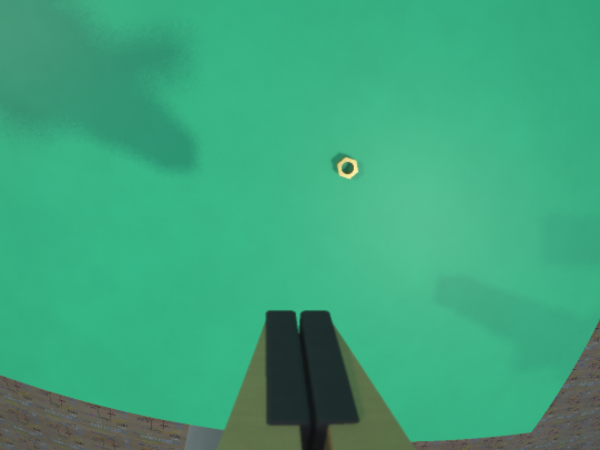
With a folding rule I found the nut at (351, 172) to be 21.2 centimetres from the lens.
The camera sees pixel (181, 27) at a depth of 18.1 centimetres.
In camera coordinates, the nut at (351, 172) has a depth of 21.2 centimetres.
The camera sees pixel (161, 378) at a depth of 25.4 centimetres.
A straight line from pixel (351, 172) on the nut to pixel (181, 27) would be 12.2 centimetres long.
